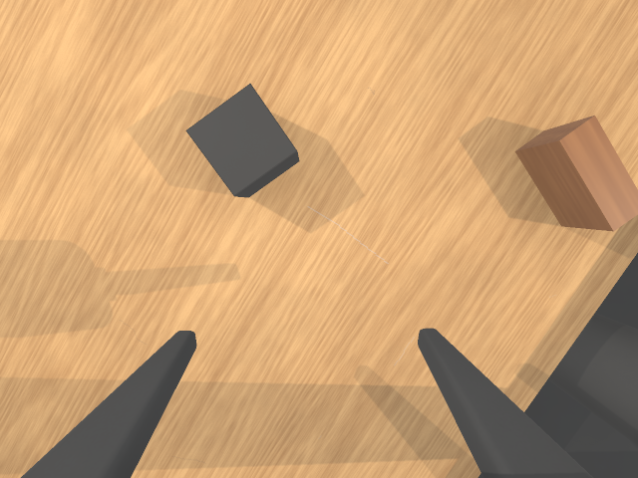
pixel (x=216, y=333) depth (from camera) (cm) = 21
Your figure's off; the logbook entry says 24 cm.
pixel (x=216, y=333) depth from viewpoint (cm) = 24
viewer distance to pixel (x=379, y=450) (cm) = 26
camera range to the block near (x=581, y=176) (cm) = 19
